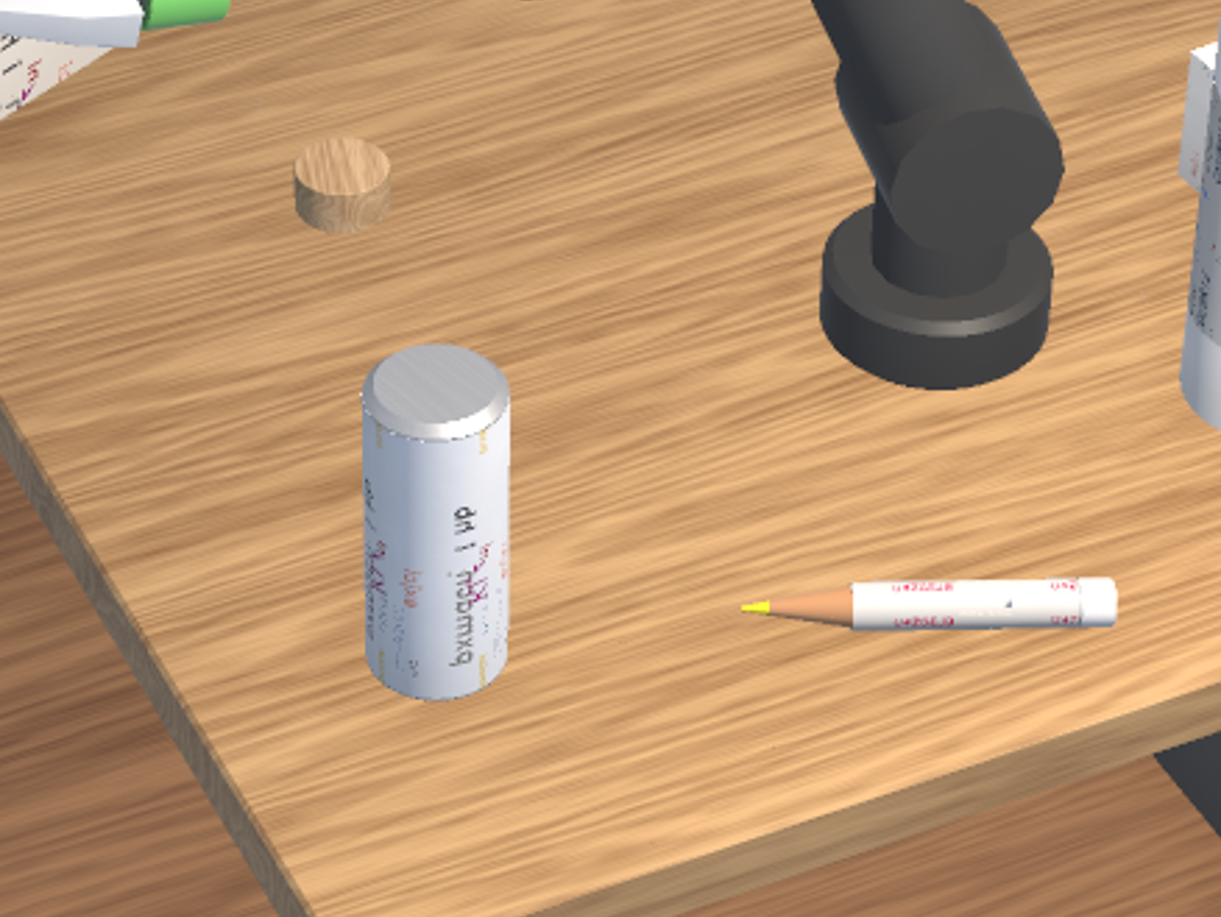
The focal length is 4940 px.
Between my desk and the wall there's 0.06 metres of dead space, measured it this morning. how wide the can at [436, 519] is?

Around 0.05 metres

